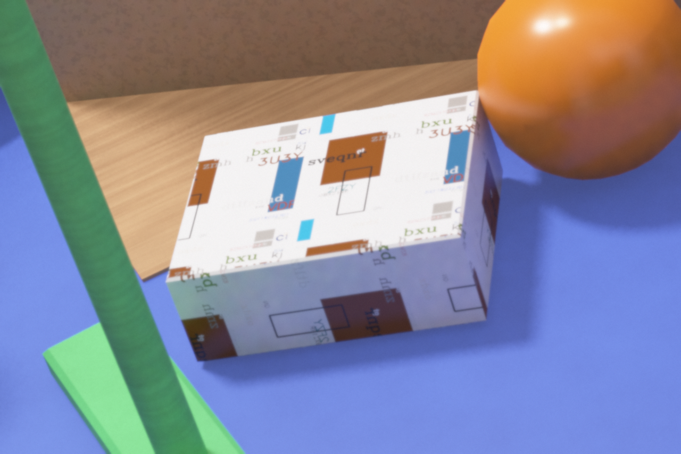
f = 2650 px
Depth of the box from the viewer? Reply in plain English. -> Relative to the camera, the box sits at a depth of 75.3 cm.
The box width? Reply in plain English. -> The box measures 9.9 cm across.
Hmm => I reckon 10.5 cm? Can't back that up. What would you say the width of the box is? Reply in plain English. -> The physical width of the box comes out to 9.9 cm.
